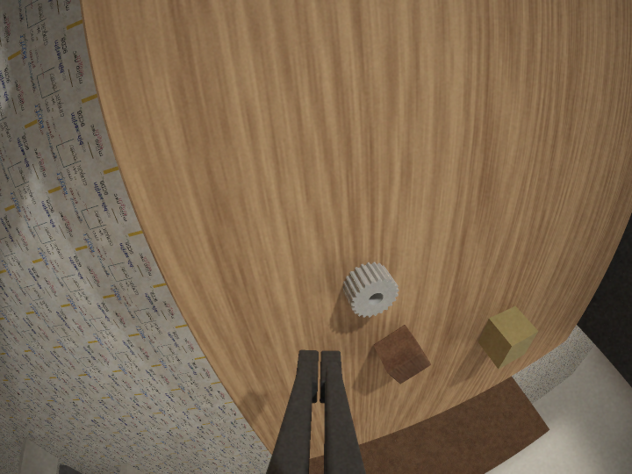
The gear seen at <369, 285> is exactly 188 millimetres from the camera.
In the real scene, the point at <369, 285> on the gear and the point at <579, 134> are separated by 230 millimetres, point to point.
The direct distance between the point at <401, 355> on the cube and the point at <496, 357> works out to 143 millimetres.
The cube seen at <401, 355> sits 233 millimetres from the camera.
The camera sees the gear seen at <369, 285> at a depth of 188 millimetres.
